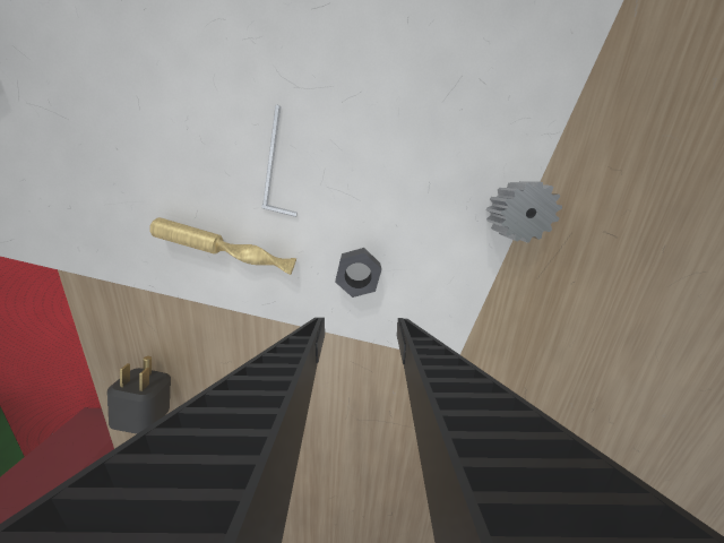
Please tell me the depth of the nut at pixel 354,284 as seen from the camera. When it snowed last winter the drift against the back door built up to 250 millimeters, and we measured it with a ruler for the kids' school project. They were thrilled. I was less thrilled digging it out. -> roughly 171 millimeters
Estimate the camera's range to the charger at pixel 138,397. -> roughly 179 millimeters
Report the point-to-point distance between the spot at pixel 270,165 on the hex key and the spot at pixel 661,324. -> roughly 281 millimeters
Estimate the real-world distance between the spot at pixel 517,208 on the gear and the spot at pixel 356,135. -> roughly 96 millimeters
